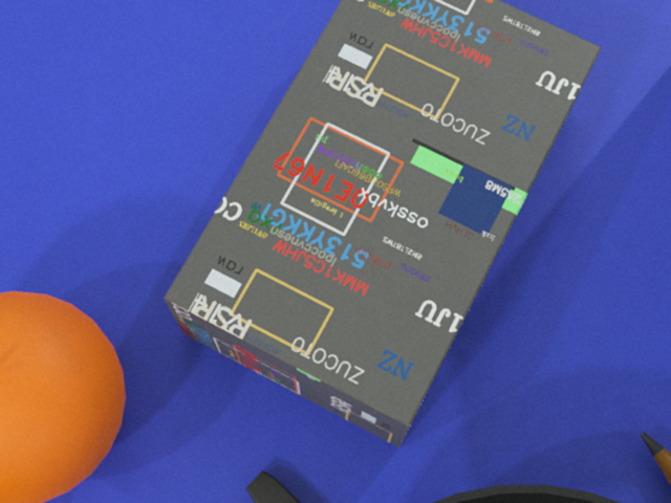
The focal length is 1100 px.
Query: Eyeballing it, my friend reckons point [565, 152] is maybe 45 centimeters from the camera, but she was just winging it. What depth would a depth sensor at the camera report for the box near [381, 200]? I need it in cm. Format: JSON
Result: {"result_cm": 42.2}
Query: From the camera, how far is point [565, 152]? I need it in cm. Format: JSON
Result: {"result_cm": 49.3}
